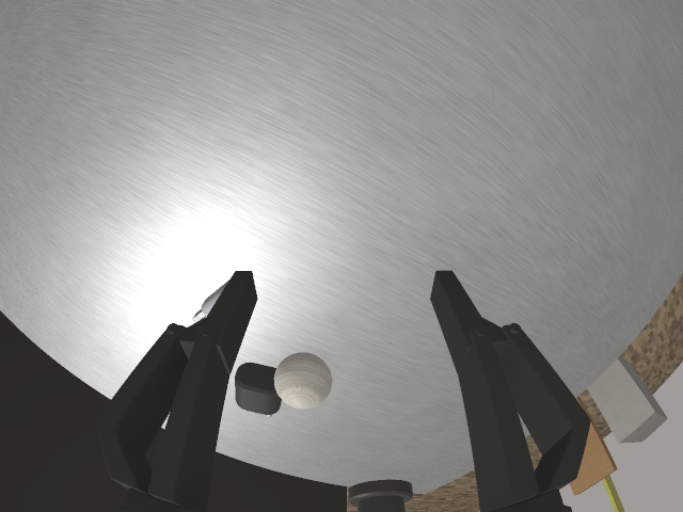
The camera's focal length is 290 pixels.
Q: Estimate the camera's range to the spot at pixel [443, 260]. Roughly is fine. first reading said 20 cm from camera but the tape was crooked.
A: 15 cm.
